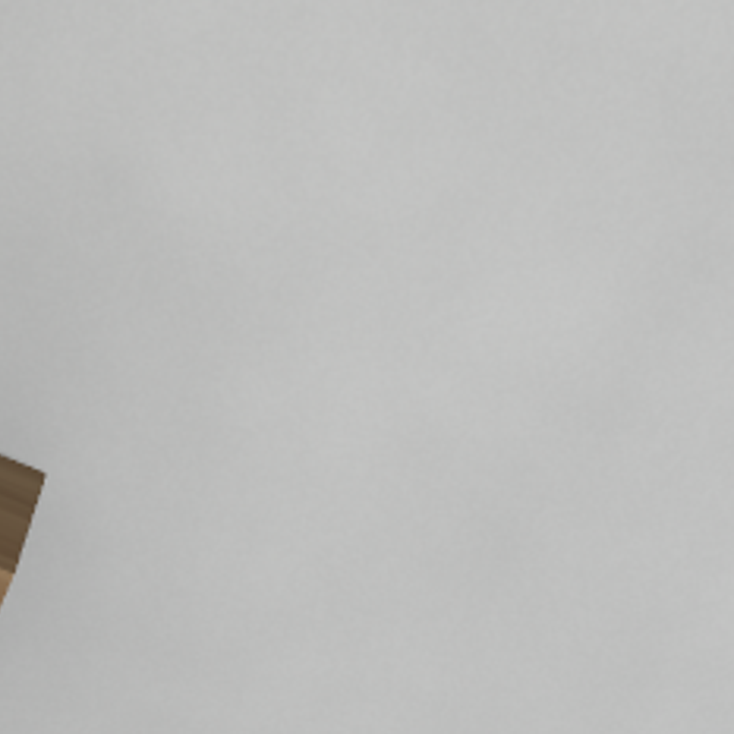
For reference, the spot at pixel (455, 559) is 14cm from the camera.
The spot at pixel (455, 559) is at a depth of 14cm.
